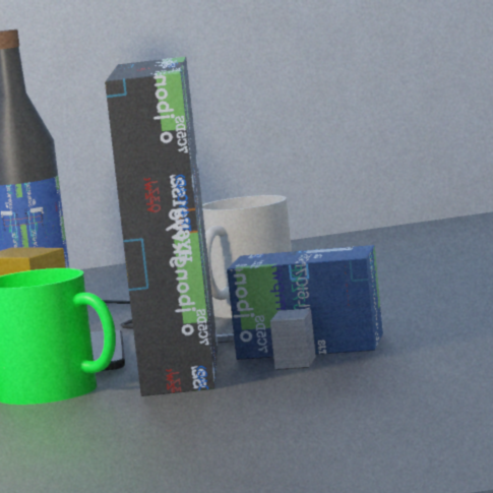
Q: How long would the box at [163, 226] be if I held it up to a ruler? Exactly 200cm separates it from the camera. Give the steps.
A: Depth = 200.0 cm (as stated)
Edge pixels: (144, 61), (181, 391)
Apparent size = sqrt((181 - 144)**2 + (391 - 61)**2) = 332 px
Focal length ~ 2270 px
Physical size = depth * apparent size / focal length = 200.0 * 332 / 2270 = 29.3 cm
